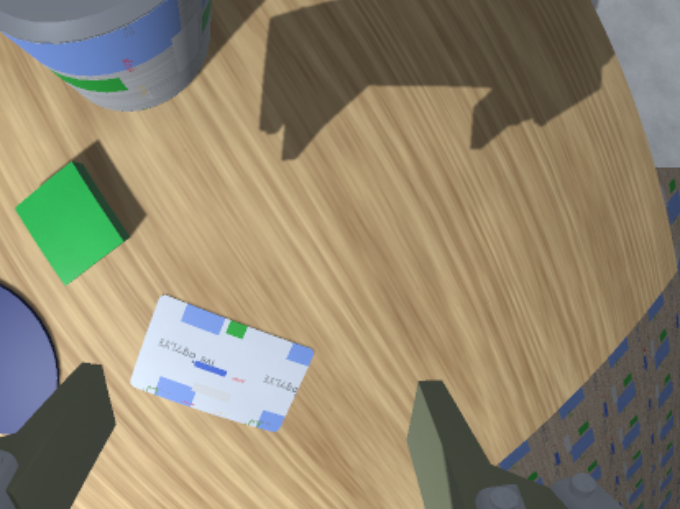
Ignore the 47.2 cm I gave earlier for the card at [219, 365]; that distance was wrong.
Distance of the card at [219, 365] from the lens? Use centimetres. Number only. 21.1
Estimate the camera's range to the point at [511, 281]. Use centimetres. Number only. 26.1
